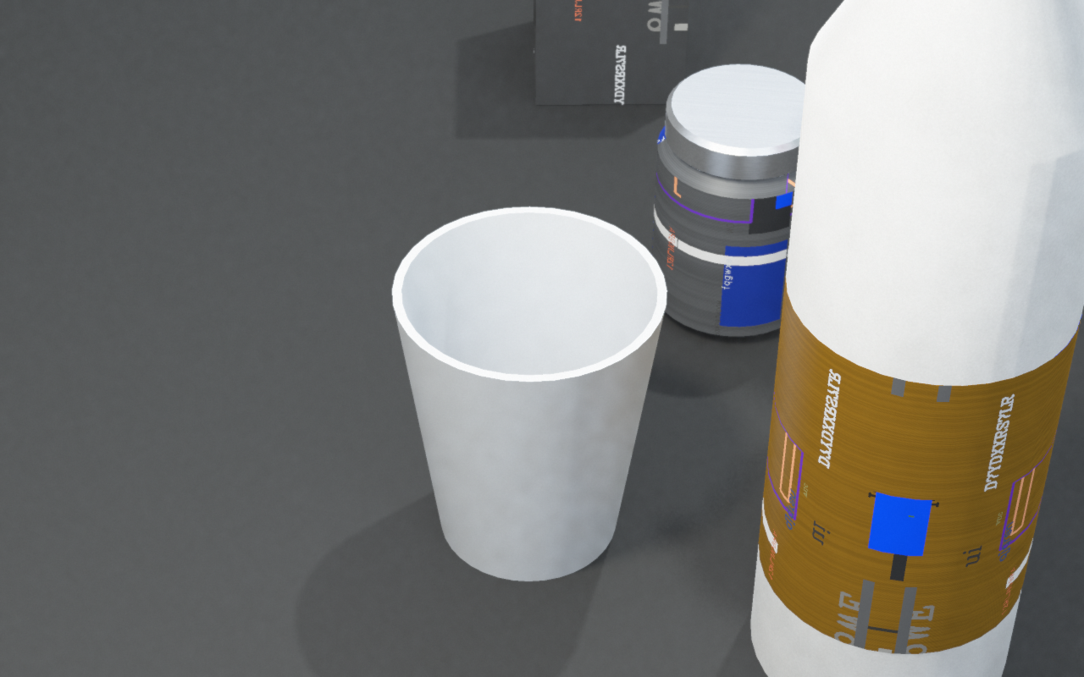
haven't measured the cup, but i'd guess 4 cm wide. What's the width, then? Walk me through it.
Depth ≈ 73.5 cm
Endpoints: (417, 417), (651, 366)
Apparent span = √((651 - 417)² + (417 - 366)²) = 239 px
Focal length ≈ 2200 px
Physical span = depth · apparent span / focal length = 73.5 · 239 / 2200 = 8.0 cm
